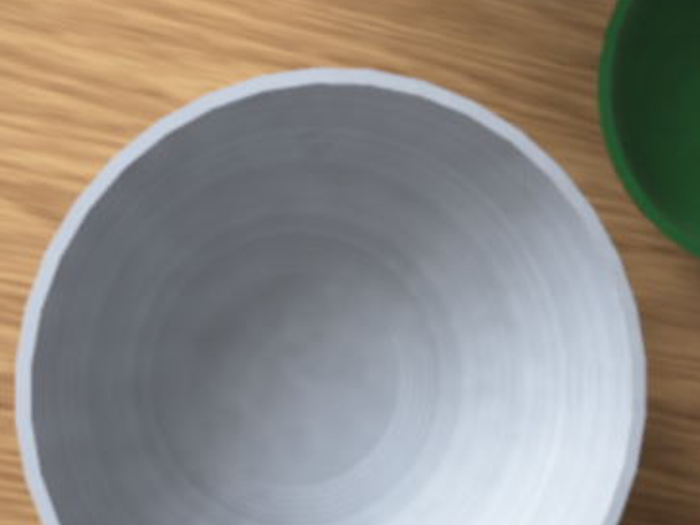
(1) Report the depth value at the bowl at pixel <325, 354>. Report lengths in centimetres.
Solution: The bowl at pixel <325, 354> has a depth from the camera of 29.7 cm.
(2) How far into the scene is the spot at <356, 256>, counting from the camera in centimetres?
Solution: Seen from the camera, the spot at <356, 256> lies at a depth of 29.8 cm.
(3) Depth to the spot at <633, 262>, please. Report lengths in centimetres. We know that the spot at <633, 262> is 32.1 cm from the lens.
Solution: Measured from the camera, the spot at <633, 262> is 32.1 cm away.
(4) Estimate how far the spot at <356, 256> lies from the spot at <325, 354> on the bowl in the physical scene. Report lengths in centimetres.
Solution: From the spot at <325, 354> on the bowl to the spot at <356, 256> it is 2.5 cm.
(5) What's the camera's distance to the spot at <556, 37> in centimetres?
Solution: Relative to the camera, the spot at <556, 37> sits at a depth of 31.9 cm.
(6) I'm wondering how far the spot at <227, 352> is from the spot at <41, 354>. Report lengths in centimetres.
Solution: The spot at <41, 354> and the spot at <227, 352> are 5.9 cm apart.
